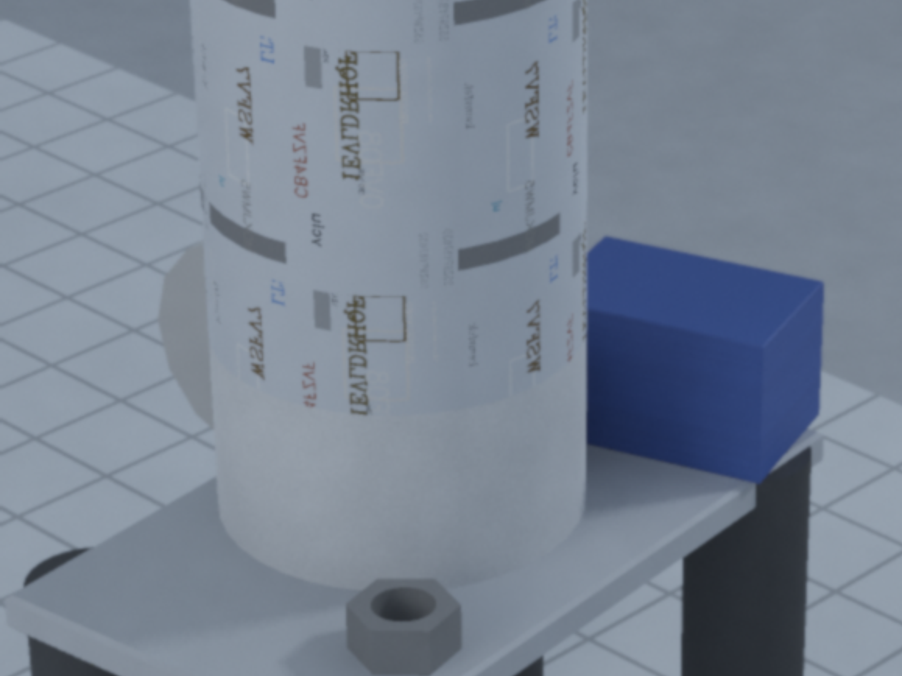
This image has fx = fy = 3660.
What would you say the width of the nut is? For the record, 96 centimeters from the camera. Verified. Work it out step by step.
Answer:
Distance from the camera = 96.0 cm (as stated)
Endpoints: (346, 626), (460, 626)
Size in pixels = 460 - 346 = 114 px
Physical size = distance from the camera × size in pixels / focal length = 96.0 × 114 / 3660 = 3.0 cm
